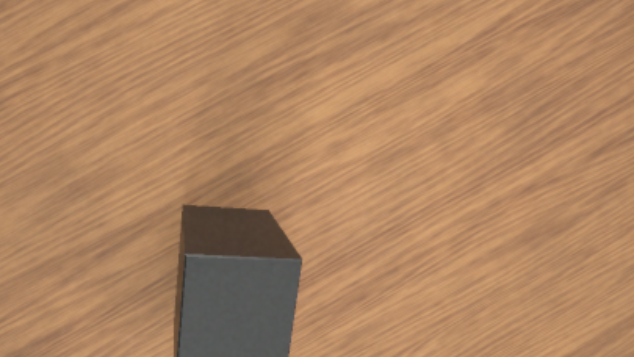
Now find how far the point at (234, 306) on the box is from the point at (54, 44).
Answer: 15.4 cm
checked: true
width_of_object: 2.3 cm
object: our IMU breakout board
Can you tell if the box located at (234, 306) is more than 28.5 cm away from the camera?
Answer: no
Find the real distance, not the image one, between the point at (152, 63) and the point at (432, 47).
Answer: 15.3 cm
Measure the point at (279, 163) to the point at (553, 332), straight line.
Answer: 23.5 cm
